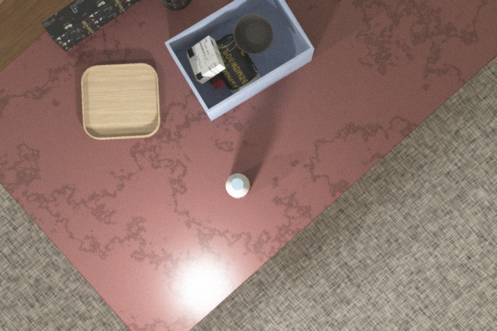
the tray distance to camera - 3.38 m
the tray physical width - 0.2 m
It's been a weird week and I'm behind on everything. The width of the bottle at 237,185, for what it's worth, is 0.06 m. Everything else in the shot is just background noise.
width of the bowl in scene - 0.1 m
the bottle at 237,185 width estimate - 0.06 m
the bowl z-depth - 3.41 m
